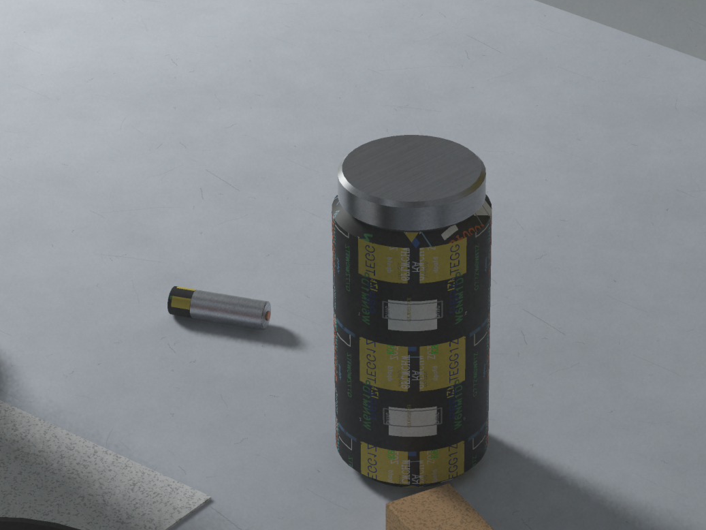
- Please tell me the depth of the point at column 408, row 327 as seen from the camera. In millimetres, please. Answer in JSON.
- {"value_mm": 1176}
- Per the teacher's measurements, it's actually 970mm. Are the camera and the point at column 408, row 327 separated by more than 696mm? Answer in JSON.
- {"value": true}
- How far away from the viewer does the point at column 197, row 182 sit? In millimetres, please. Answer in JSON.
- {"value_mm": 1216}
